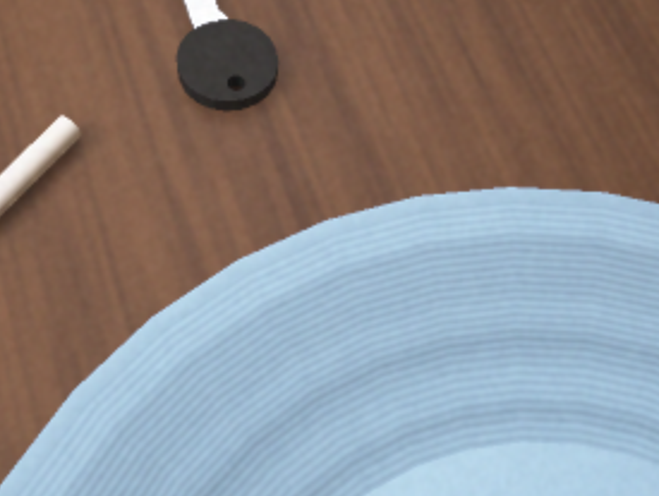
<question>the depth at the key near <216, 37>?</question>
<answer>Approx. 21.4 cm</answer>
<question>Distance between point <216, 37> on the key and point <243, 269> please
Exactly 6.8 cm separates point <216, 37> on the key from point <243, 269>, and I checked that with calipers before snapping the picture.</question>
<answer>6.8 cm</answer>
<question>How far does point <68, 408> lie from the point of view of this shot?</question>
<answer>Approx. 15.4 cm</answer>
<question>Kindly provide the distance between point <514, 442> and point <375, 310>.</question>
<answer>Approx. 3.6 cm</answer>
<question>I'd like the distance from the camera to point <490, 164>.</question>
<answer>Approx. 20.8 cm</answer>
